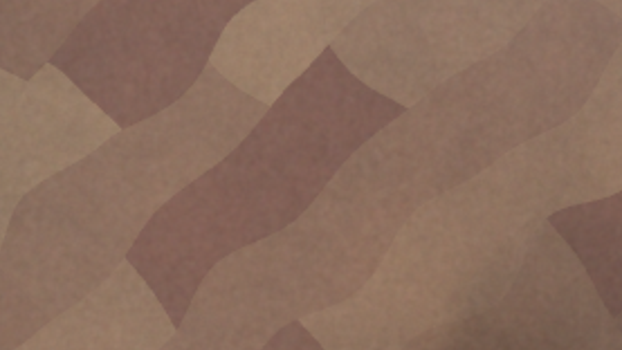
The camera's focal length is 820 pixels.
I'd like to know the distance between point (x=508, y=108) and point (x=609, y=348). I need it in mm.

Roughly 76 millimetres.

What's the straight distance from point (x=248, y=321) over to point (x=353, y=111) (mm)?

It's about 69 millimetres.

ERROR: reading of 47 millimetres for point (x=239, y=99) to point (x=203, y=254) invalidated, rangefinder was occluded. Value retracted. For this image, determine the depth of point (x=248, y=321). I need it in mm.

244 millimetres, roughly.

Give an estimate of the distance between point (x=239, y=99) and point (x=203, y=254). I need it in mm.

46 millimetres or so.

